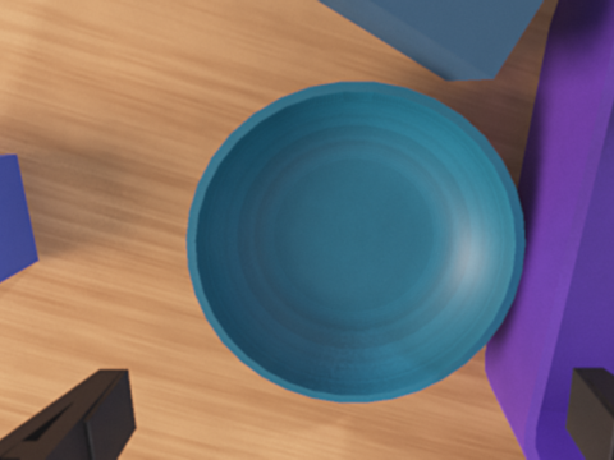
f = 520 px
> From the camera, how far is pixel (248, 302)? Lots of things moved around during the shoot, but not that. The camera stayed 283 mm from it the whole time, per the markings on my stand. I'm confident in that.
283 mm
